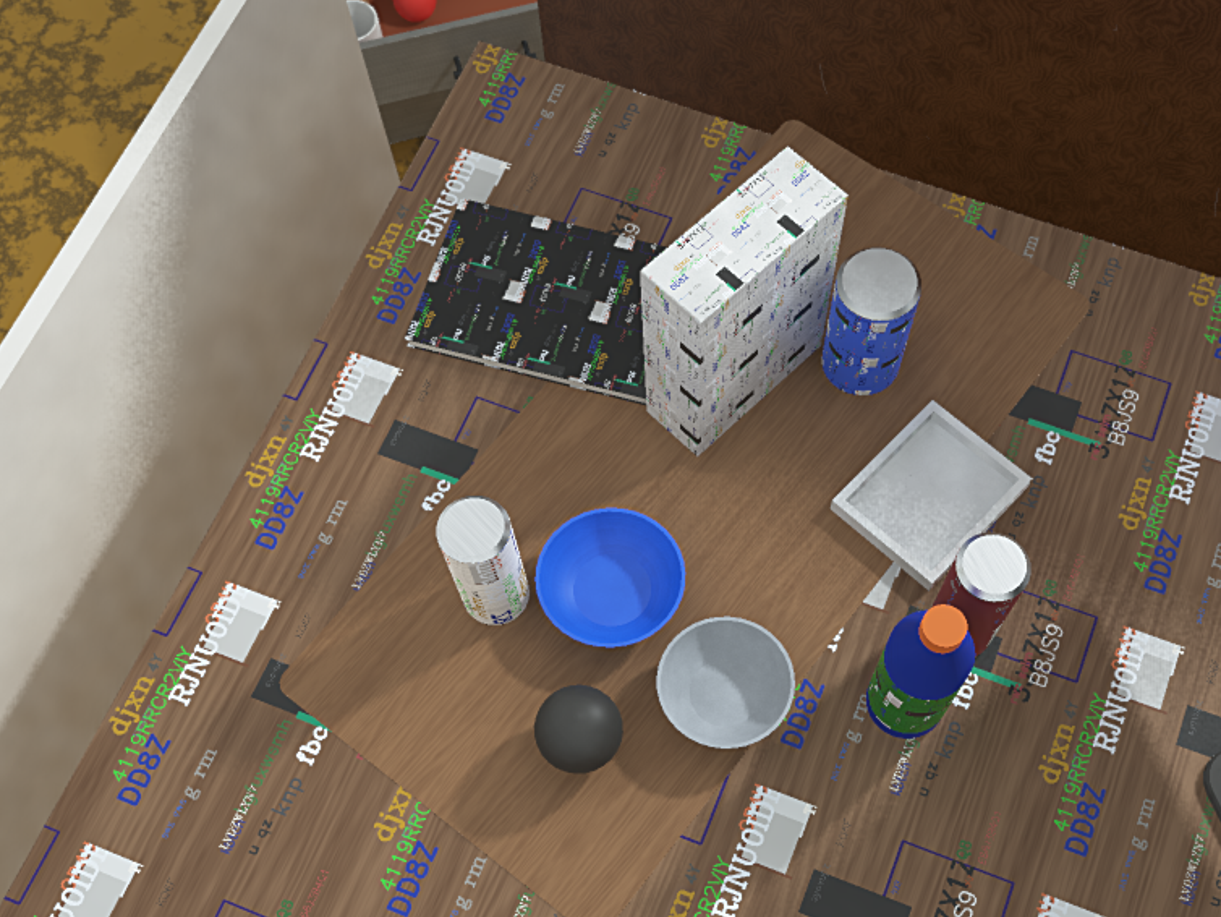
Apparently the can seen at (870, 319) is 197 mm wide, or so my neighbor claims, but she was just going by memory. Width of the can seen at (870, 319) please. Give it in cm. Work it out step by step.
Distance from the camera ≈ 106.2 cm
Edges: (832, 310), (909, 332)
Span in the image = sqrt((909 - 832)^2 + (332 - 310)^2) = 80 px
Focal length ≈ 1370 px
Actual span = distance from the camera * span in the image / focal length = 106.2 * 80 / 1370 = 6.2 cm
